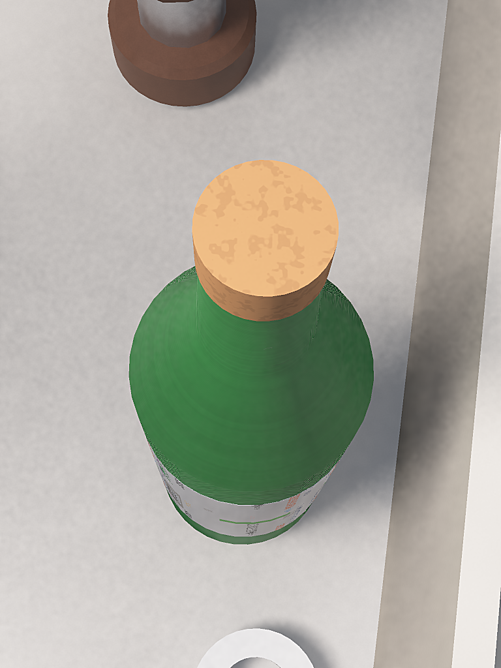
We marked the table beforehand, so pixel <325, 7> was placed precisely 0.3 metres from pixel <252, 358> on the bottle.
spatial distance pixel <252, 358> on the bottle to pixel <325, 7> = 0.3 metres
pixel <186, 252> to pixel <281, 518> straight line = 0.139 metres
